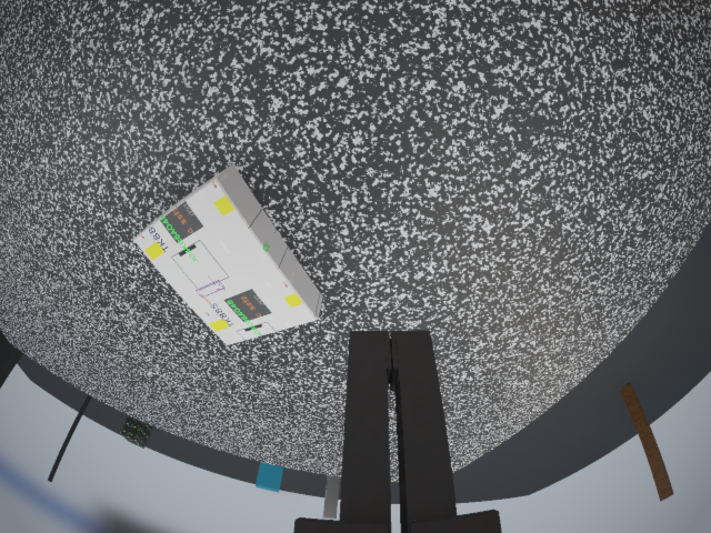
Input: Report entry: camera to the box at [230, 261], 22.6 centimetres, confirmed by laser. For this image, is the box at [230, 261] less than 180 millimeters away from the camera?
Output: Nope
